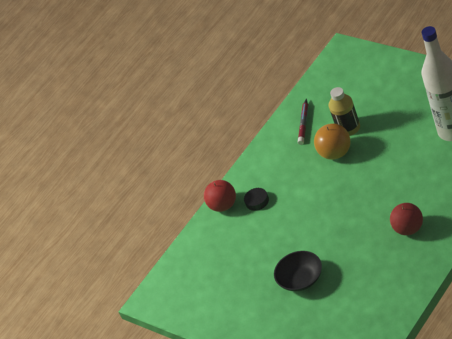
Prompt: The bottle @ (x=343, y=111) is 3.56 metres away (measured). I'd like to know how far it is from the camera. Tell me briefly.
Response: According to the information above, 3.56 metres.

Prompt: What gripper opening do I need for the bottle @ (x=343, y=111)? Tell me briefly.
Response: 0.06 metres wide.

